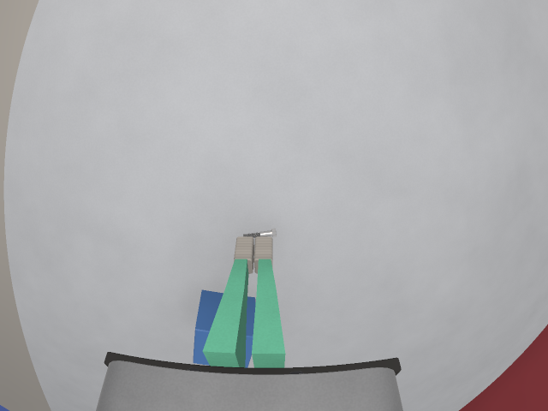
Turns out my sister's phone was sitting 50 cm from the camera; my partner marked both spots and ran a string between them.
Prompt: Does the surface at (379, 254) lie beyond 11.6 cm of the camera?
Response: Yes.

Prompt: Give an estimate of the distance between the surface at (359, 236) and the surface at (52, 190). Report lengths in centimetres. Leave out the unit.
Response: 18

